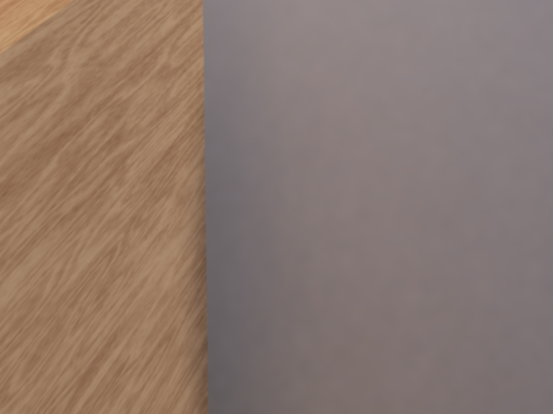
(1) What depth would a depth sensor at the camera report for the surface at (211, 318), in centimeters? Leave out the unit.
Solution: 121.5
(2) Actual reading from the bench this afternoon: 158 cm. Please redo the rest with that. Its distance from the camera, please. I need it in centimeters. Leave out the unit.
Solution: 158
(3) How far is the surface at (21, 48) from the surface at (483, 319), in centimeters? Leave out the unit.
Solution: 59.4
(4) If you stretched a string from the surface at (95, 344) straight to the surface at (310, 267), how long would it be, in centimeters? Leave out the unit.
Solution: 37.6
